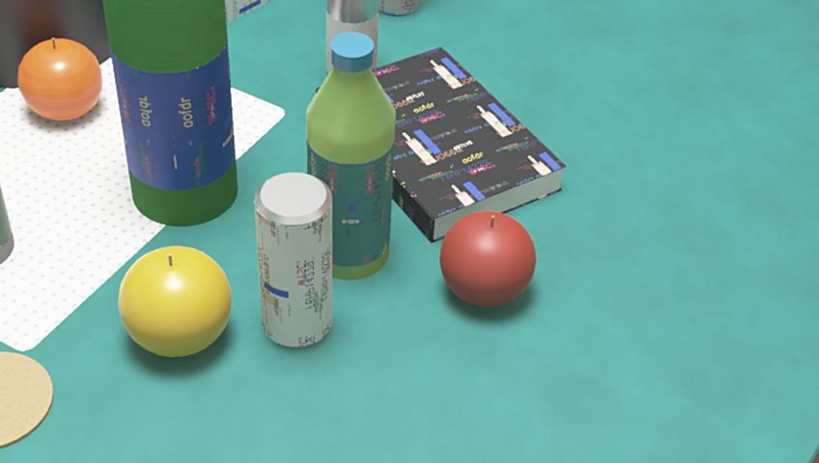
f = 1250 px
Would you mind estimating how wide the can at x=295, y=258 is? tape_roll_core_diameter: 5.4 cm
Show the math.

Distance ≈ 87.7 cm
Endpoints: (258, 260), (331, 260)
Apparent size = 331 - 258 = 73 px
Actual size = distance × apparent size / focal length = 87.7 × 73 / 1250 = 5.1 cm
